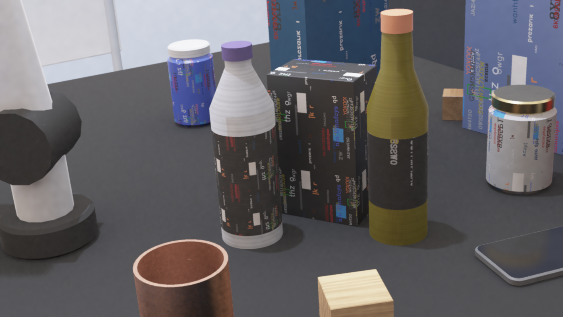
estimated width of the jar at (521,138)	7.2 cm
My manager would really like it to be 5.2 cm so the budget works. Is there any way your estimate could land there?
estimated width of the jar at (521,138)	7.2 cm
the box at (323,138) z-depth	81.2 cm
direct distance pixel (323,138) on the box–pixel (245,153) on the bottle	9.5 cm
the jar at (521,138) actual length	12.4 cm
